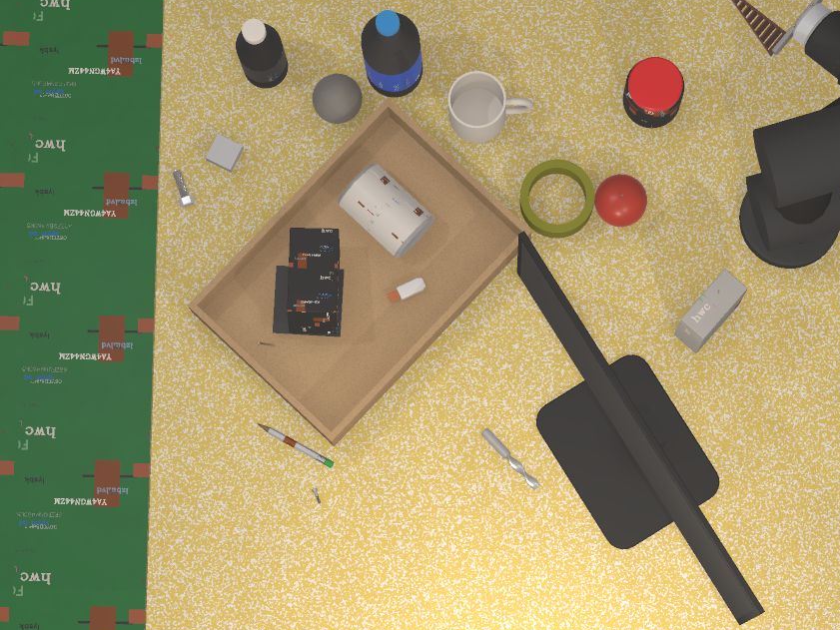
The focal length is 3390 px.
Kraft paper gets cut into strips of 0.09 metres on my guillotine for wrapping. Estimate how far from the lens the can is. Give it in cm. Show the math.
True span ~ 11.7 cm
Edge pixels: (353, 179), (418, 240)
Span in pixels = sqrt((418 - 353)**2 + (240 - 179)**2) = 89 px
Distance = focal length * true span / span in pixels = 3390 * 11.7 / 89 = 445.7 cm
